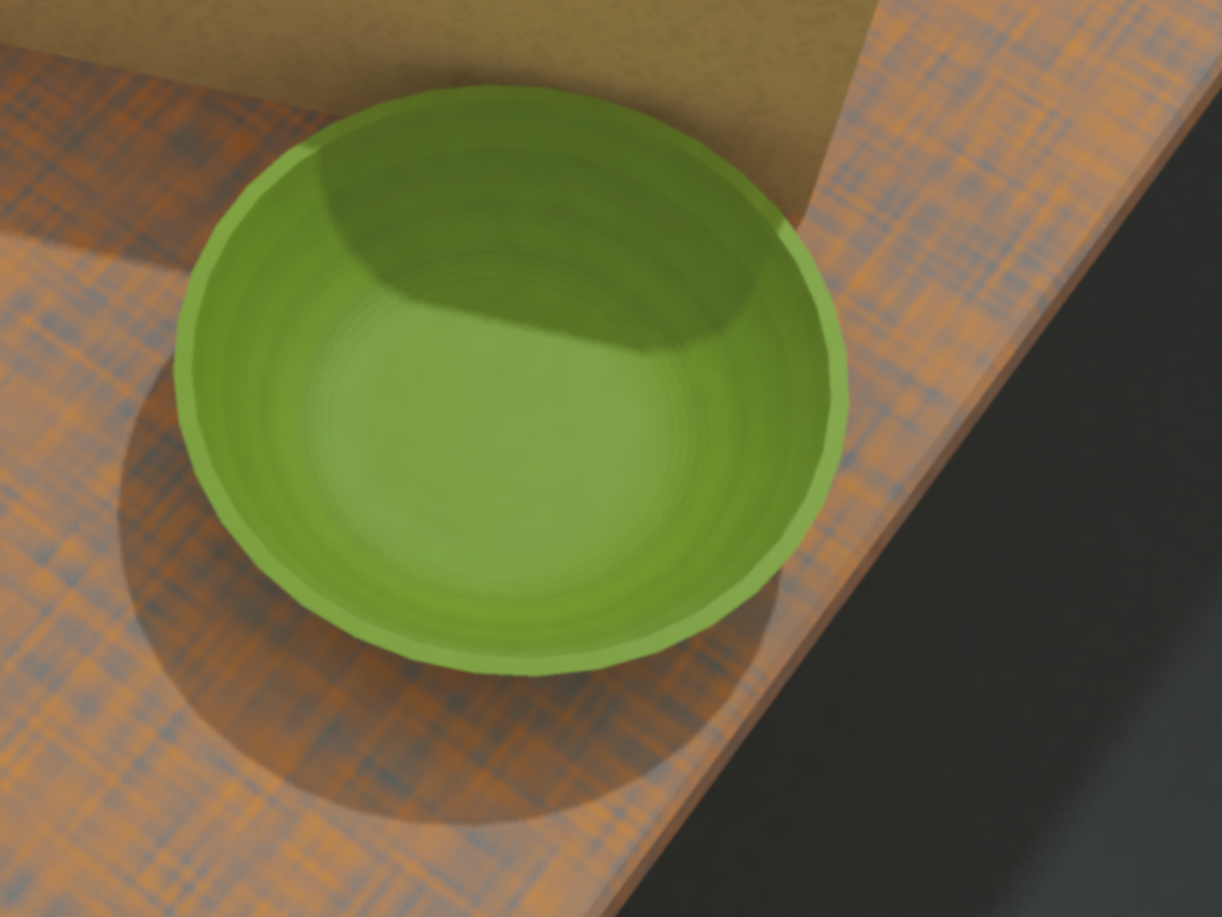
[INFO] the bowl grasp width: 11.2 centimeters
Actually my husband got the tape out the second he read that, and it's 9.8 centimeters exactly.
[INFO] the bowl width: 9.8 centimeters
